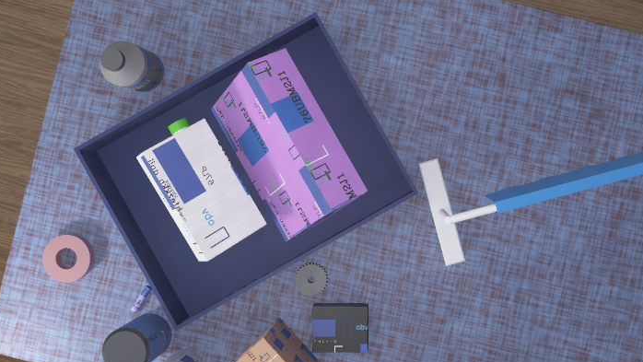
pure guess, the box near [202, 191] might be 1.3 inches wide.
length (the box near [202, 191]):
6.7 inches.
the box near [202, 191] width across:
4.1 inches.
